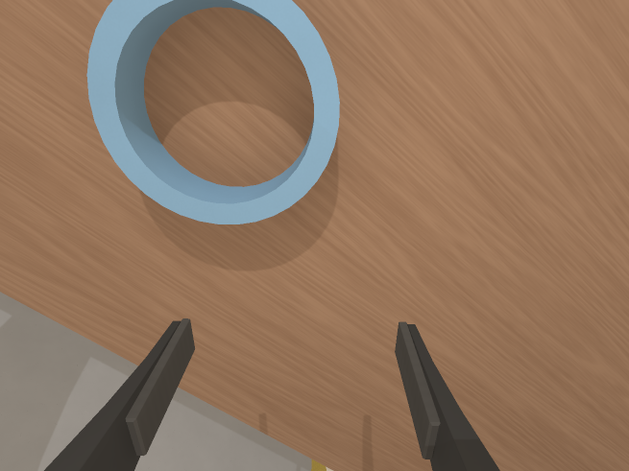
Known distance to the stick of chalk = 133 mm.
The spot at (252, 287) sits 199 mm from the camera.
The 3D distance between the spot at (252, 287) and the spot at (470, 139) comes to 137 mm.
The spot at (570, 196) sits 173 mm from the camera.
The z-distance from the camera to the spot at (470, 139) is 162 mm.
